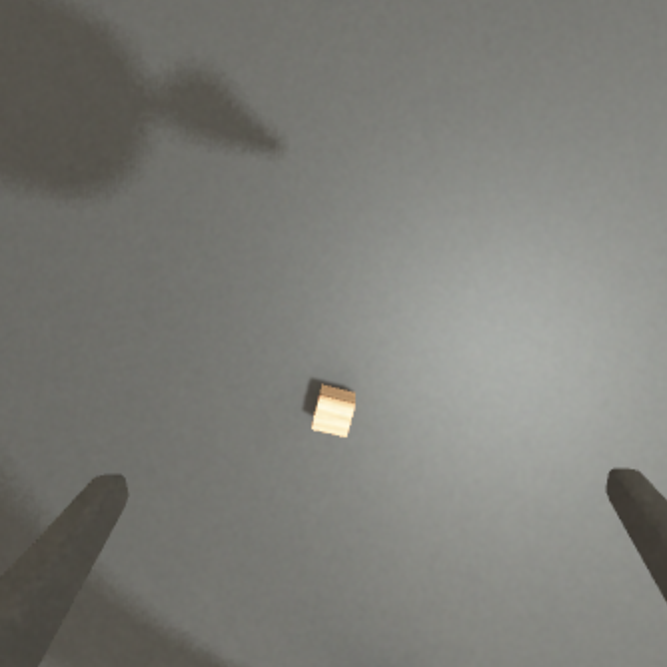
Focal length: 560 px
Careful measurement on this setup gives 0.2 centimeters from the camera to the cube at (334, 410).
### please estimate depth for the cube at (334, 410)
It looks closer to 36.7 centimeters, so I'd double-check that 0.2 centimeters.

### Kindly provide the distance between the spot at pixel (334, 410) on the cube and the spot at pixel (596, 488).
20.2 centimeters.

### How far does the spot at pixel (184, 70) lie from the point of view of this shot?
35.1 centimeters.

